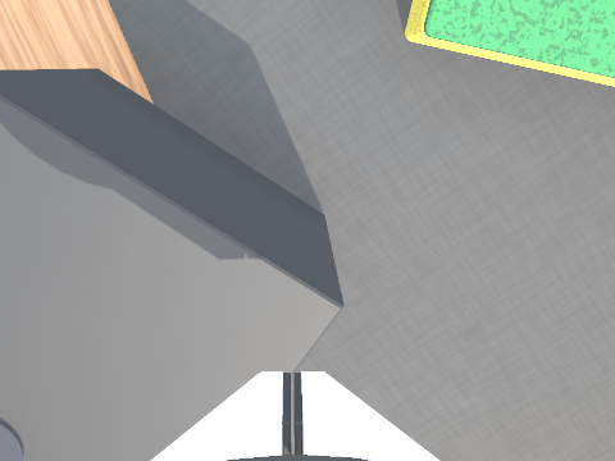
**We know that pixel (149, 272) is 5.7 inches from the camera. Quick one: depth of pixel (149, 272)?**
5.7 inches

